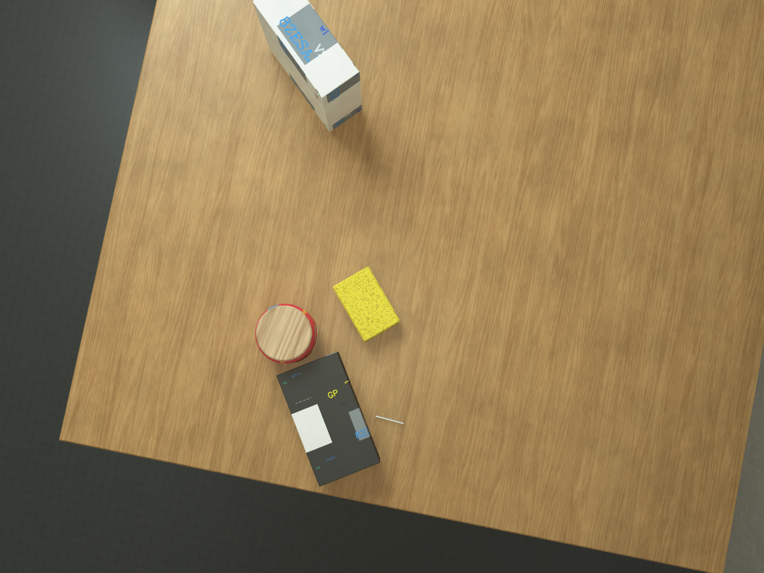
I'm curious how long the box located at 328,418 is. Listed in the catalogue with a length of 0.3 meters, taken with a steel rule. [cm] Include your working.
Real size ≈ 30.0 cm, as given
Answer: 30.0 cm
